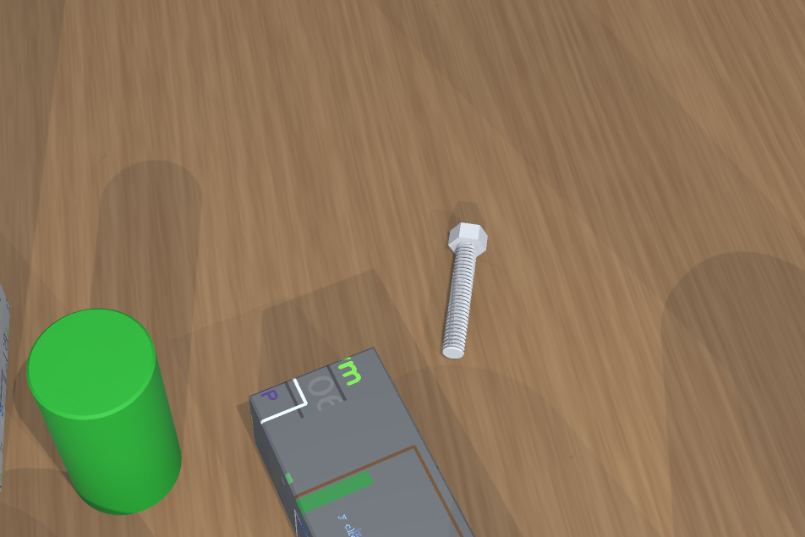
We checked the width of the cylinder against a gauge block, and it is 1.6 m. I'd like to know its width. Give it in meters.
That 1.6 m doesn't fit this picture. I'd estimate 0.035 m.
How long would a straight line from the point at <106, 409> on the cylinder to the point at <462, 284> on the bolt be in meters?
0.151 m or so.
